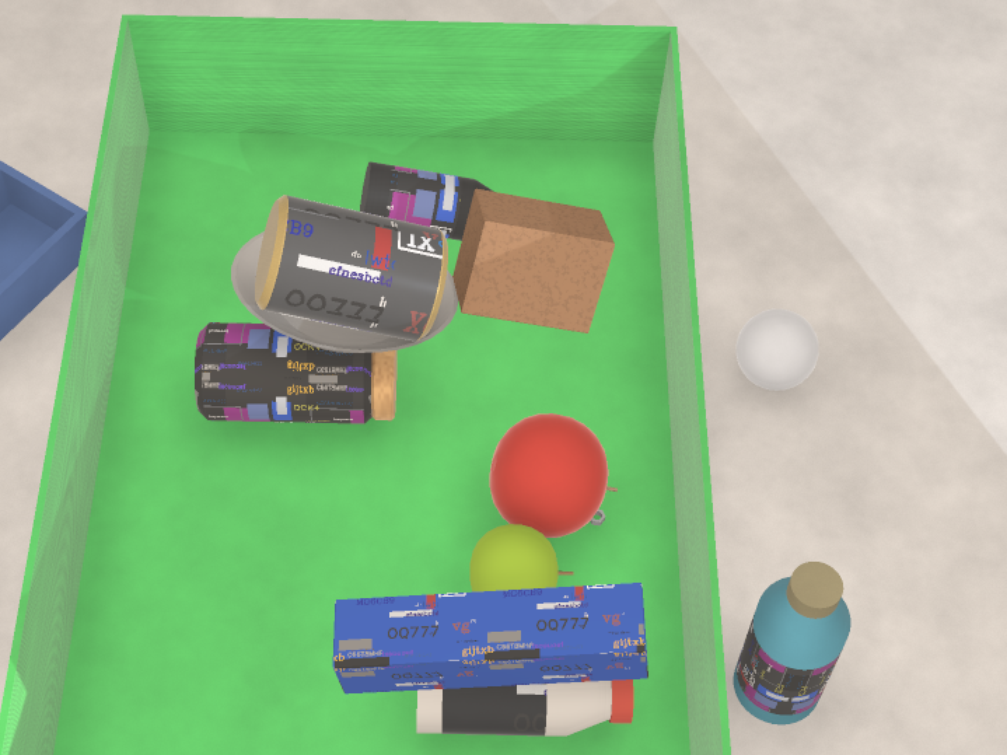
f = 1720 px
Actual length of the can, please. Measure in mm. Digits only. 119
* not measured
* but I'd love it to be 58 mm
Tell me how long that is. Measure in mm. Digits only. 119
